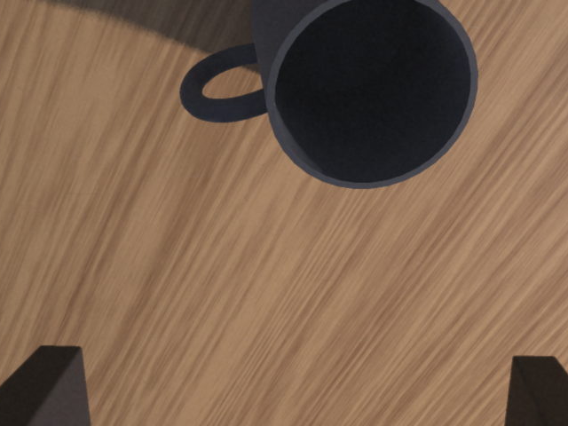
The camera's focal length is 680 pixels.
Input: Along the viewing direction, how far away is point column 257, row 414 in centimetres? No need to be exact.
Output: around 50 cm
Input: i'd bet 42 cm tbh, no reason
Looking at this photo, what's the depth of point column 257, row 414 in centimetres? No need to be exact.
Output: around 50 cm
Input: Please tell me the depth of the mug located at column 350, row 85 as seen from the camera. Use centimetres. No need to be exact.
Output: around 37 cm
